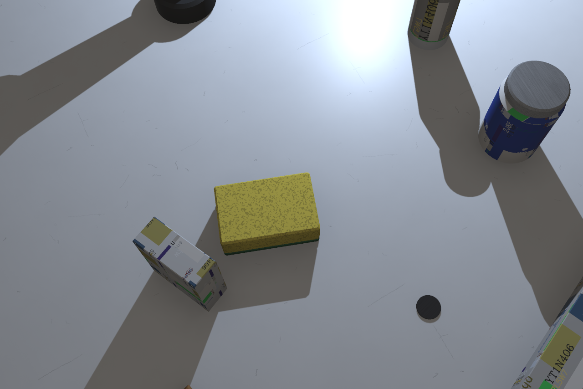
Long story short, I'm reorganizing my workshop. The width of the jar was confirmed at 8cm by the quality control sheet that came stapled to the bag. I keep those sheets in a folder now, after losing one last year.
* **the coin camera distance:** 76cm
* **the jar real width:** 8cm
